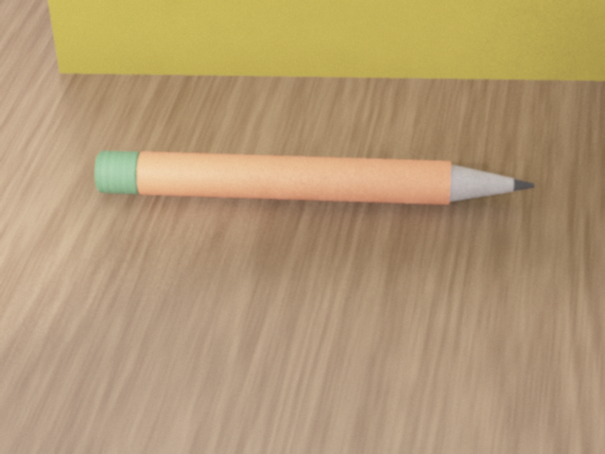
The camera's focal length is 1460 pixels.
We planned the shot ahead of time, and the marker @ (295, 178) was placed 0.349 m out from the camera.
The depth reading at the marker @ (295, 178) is 0.349 m.
